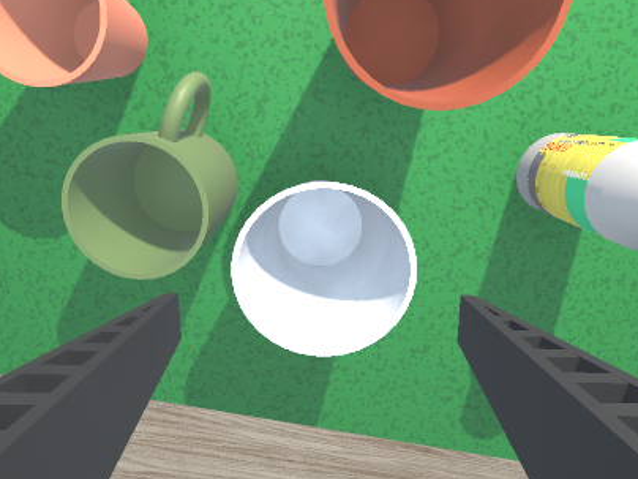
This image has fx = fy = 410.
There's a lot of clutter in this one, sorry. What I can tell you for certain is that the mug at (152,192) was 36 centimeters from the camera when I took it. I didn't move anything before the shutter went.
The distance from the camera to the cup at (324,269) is 38 centimeters.
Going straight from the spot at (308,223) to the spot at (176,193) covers 12 centimeters.
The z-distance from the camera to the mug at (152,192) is 36 centimeters.
